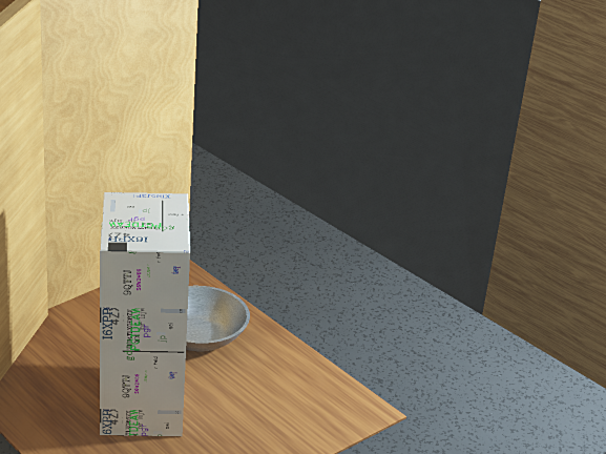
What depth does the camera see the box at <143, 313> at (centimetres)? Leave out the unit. 101.7
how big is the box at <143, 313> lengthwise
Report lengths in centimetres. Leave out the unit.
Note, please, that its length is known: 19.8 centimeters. 19.8
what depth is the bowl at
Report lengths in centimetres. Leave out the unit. 121.7
